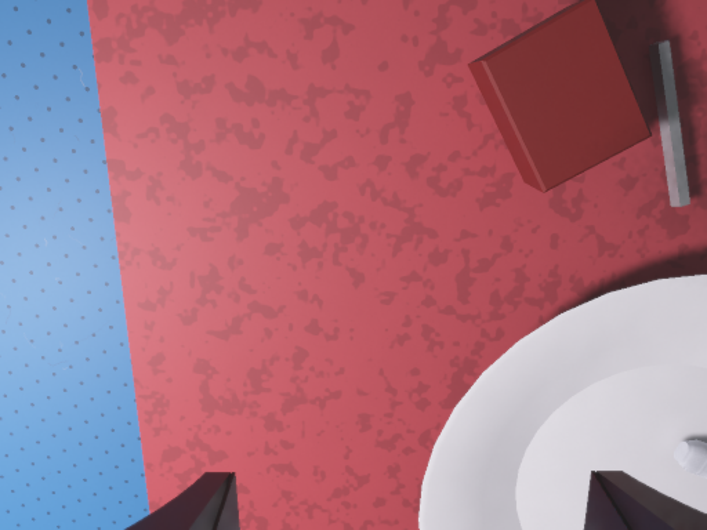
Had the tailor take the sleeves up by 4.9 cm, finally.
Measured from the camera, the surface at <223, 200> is 23.8 cm away.
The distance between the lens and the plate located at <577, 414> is 25.9 cm.
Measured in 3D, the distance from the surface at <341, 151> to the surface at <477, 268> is 7.6 cm.
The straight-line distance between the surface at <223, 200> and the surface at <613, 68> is 15.5 cm.
